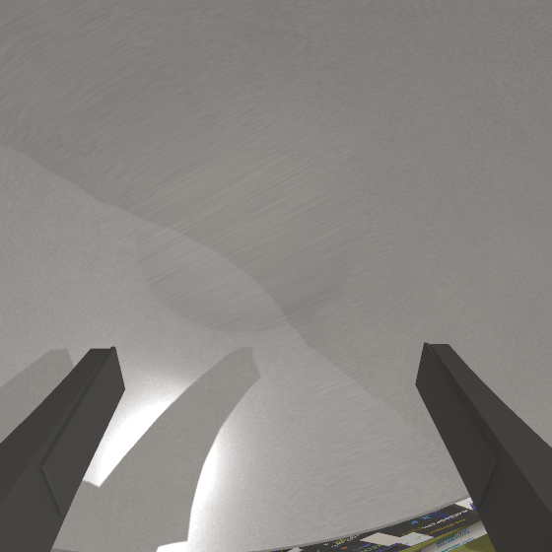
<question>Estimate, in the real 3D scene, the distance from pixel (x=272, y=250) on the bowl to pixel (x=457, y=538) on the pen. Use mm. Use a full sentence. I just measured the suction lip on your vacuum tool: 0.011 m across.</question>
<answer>A straight line from pixel (x=272, y=250) on the bowl to pixel (x=457, y=538) on the pen would be 388 mm long.</answer>
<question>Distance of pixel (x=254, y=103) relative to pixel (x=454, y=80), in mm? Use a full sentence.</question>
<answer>The vector from pixel (x=454, y=80) to pixel (x=254, y=103) has a length of 42 mm.</answer>
